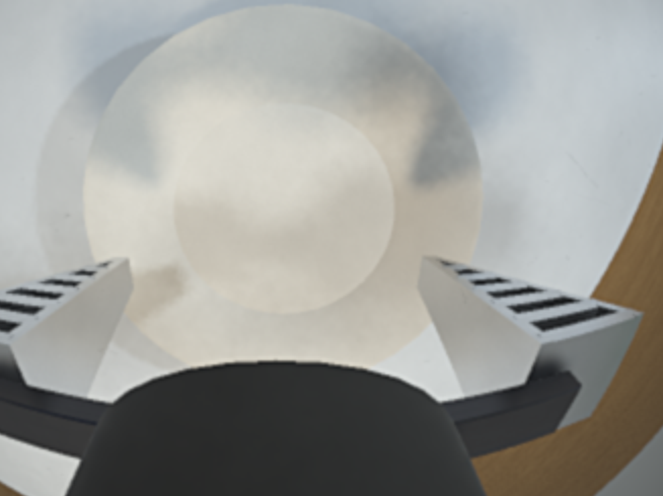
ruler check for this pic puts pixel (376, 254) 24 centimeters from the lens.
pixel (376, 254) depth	24 centimeters
